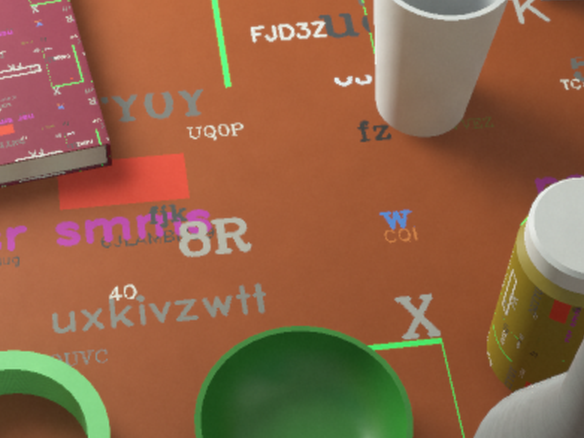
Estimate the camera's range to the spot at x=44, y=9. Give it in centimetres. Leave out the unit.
88.2
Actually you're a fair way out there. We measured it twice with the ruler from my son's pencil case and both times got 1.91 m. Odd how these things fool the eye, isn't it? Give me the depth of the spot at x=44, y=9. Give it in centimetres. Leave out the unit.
191
